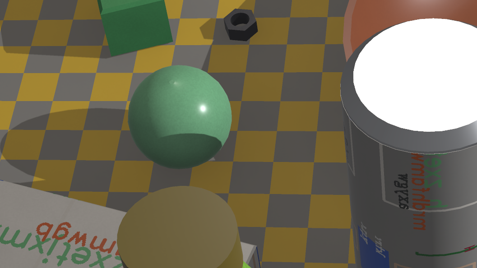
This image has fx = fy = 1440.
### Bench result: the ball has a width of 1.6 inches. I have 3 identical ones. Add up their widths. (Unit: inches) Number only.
4.8

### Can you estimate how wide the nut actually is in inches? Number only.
0.5

